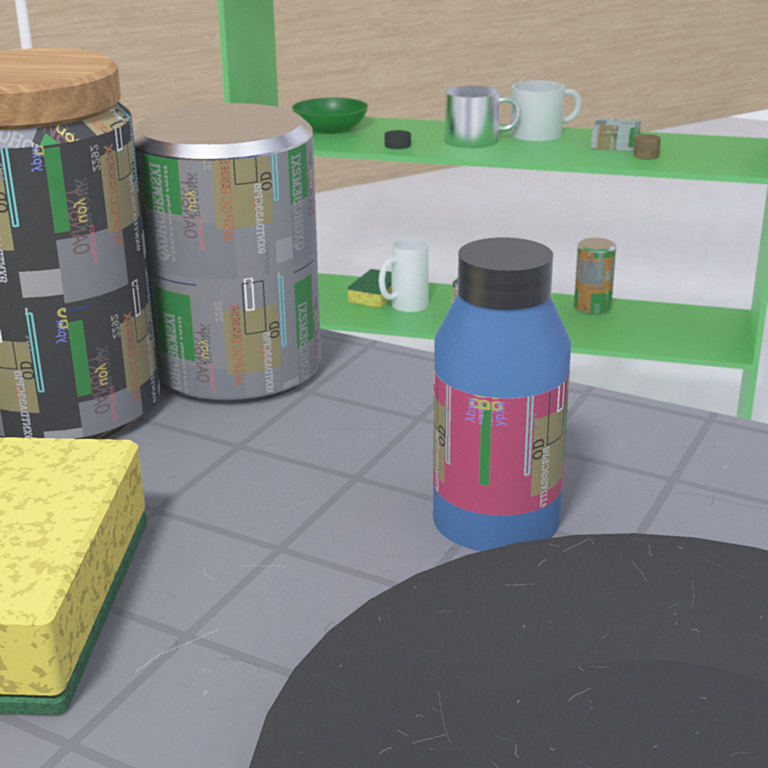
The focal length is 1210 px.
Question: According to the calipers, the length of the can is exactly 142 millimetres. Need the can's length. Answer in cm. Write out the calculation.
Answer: True span ≈ 14.2 cm (your figure)
There's nothing to calculate: the length is 14.2 cm.
